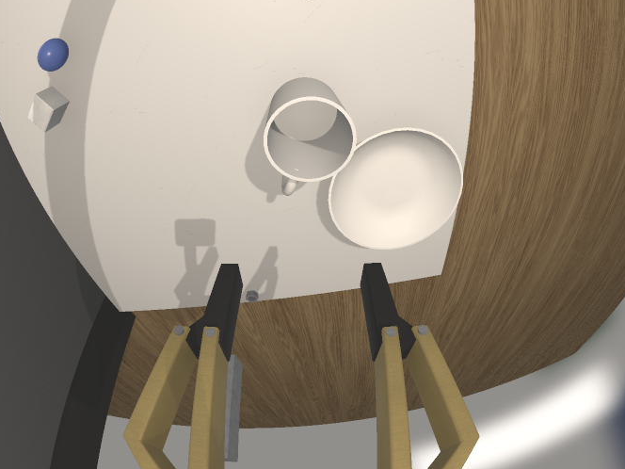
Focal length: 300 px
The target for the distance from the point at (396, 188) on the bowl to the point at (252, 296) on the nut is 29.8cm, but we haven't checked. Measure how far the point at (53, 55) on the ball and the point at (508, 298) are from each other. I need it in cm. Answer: It's about 270.2cm.
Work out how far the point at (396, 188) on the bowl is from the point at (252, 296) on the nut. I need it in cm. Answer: Around 28.5cm.
